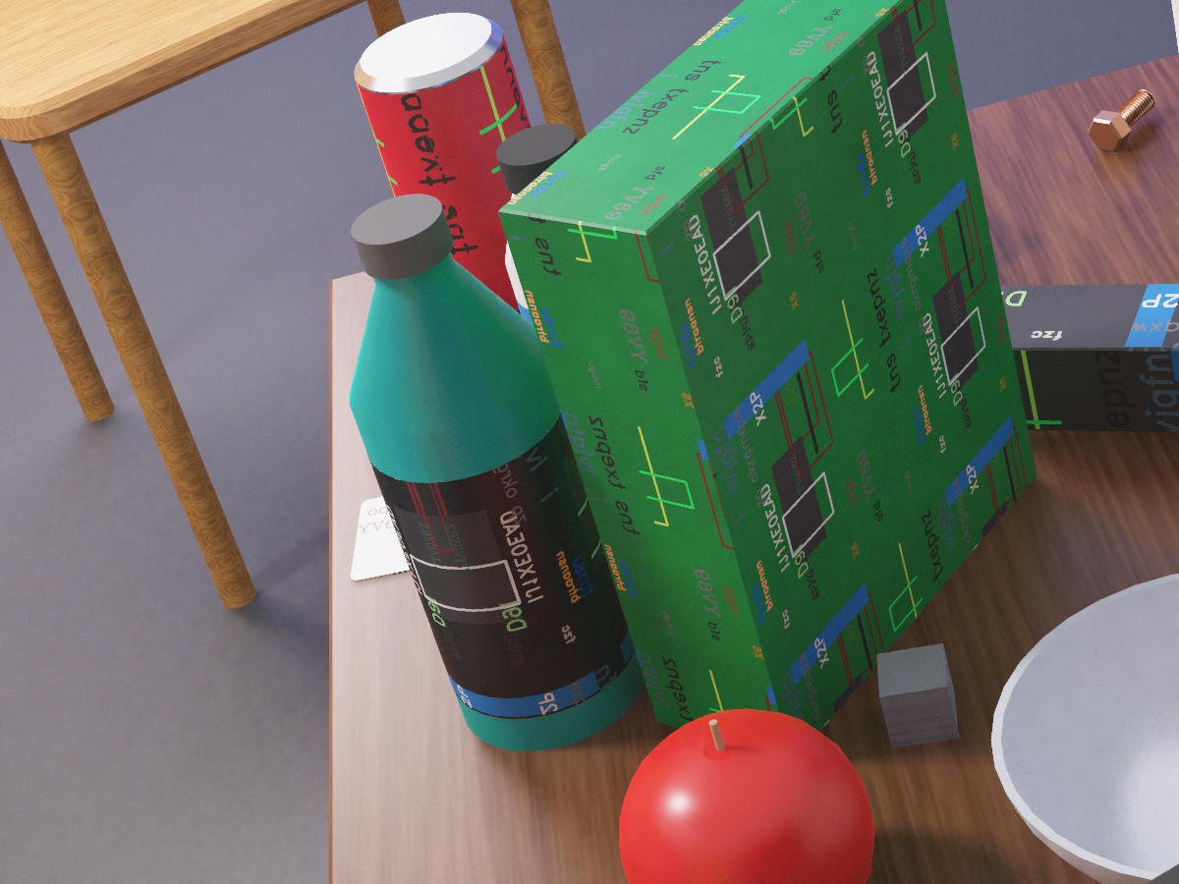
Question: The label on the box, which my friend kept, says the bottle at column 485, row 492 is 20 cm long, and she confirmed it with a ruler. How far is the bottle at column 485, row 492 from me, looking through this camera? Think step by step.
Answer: True size = 20.0 cm, as given
Edge pixels: (389, 198), (560, 746)
Size in pixels = sqrt((560 - 389)**2 + (746 - 198)**2) = 574 px
Focal length ~ 2610 px
Depth = focal length * true size / size in pixels = 2610 * 20.0 / 574 = 90.9 cm
